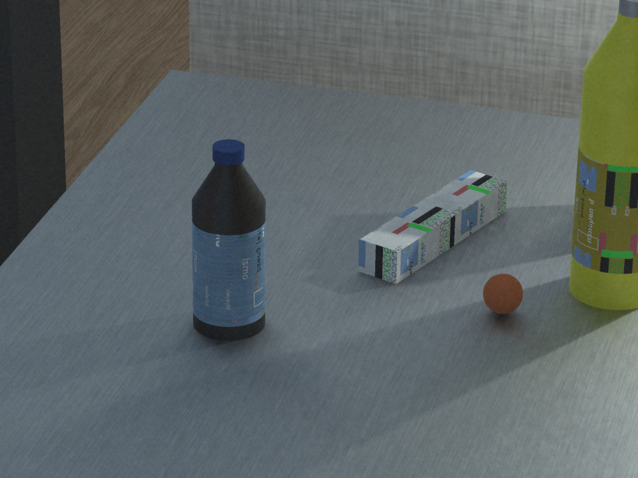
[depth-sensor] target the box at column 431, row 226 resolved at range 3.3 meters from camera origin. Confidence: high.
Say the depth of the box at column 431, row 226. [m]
3.3 meters
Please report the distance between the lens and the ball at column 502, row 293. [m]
3.15 meters
